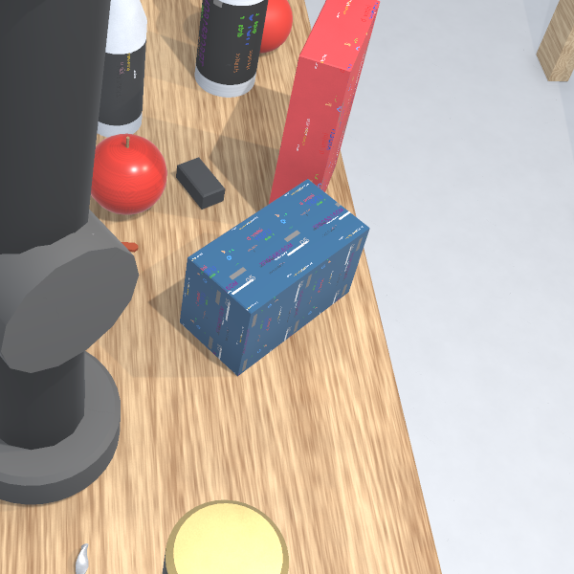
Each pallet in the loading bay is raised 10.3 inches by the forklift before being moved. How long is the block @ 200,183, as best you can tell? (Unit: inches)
1.8
